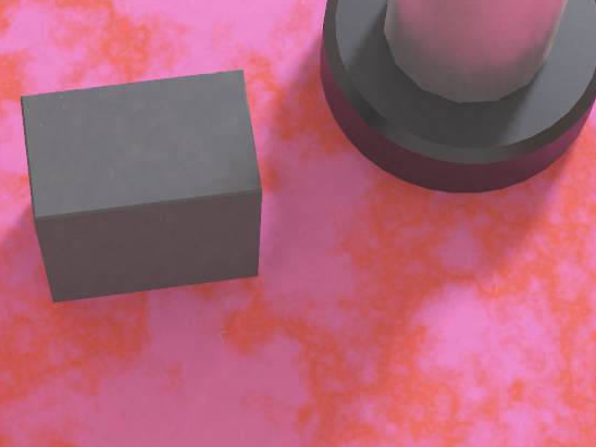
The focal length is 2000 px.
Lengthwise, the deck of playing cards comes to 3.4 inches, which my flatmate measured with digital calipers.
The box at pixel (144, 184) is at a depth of 24.6 inches.
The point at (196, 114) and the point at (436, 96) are 3.9 inches apart.
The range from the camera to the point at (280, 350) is 27.2 inches.
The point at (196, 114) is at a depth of 25 inches.
